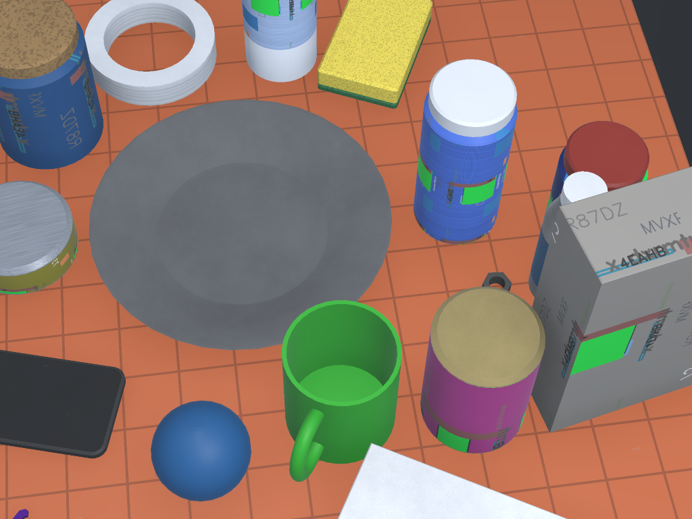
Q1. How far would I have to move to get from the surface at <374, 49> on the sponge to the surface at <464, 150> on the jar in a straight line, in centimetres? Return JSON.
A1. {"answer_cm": 21.2}

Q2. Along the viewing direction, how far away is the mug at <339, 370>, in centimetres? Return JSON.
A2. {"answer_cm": 93.4}

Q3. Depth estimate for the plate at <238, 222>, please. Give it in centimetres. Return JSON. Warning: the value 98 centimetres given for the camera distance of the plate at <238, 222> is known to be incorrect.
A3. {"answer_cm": 100.1}

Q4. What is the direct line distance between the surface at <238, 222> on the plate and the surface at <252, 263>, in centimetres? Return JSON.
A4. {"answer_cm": 3.9}

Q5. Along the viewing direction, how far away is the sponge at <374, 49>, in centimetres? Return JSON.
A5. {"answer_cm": 107.1}

